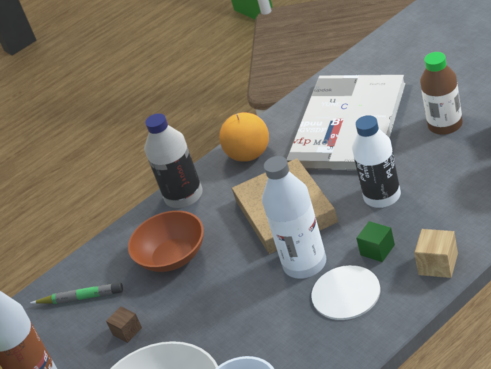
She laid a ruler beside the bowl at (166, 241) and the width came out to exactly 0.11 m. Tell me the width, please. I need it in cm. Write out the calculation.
Physical size = 11.0 cm (your figure)
So the width is 11.0 cm.
